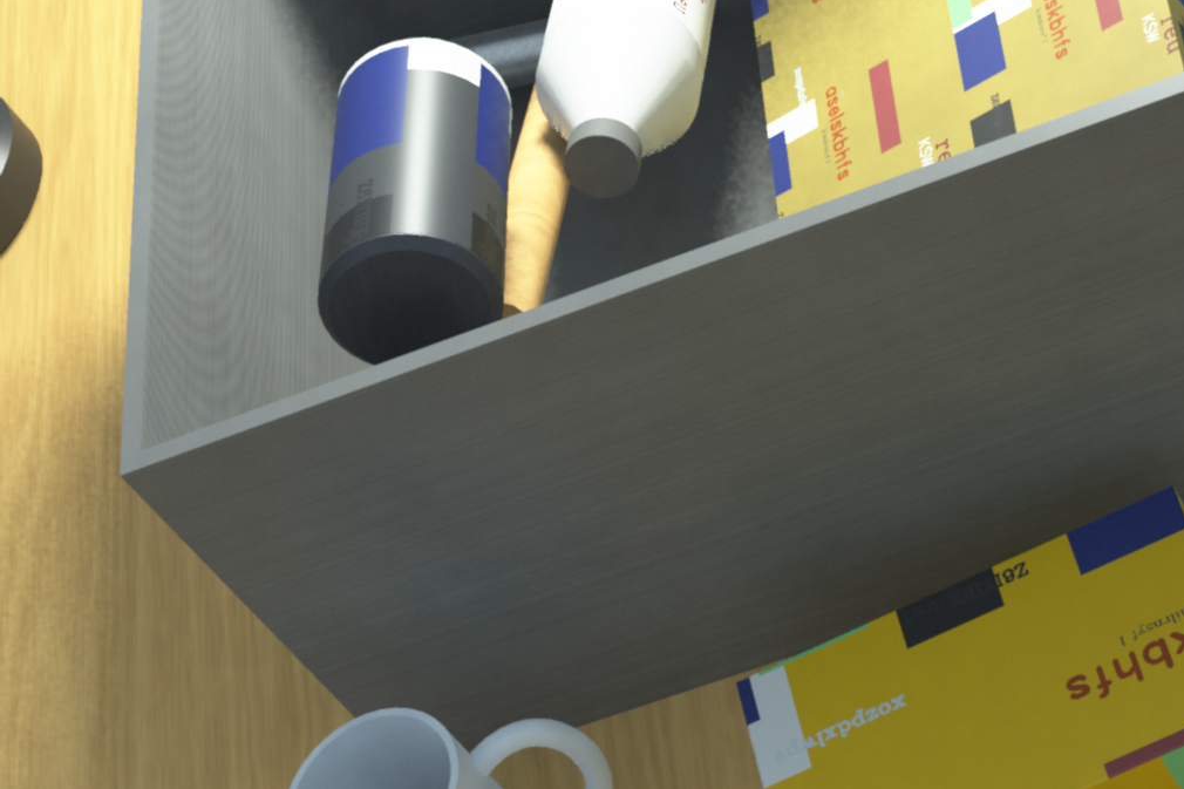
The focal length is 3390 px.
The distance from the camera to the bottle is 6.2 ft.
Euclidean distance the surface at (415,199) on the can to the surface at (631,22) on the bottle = 0.9 ft
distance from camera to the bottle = 6.2 ft
